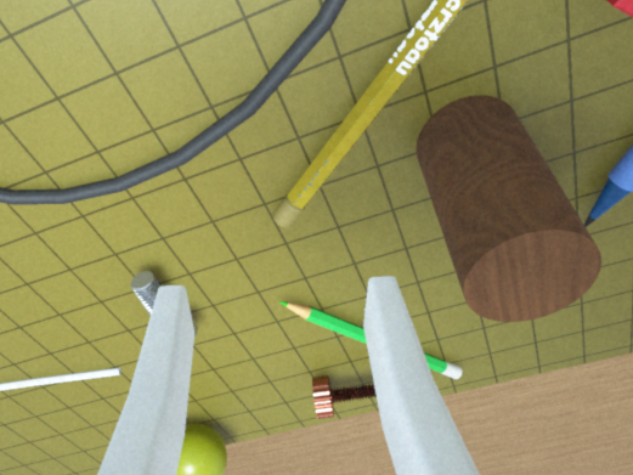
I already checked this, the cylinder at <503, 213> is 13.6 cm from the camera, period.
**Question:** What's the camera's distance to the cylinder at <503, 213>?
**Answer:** 13.6 cm

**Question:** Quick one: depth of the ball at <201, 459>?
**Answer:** 26.2 cm

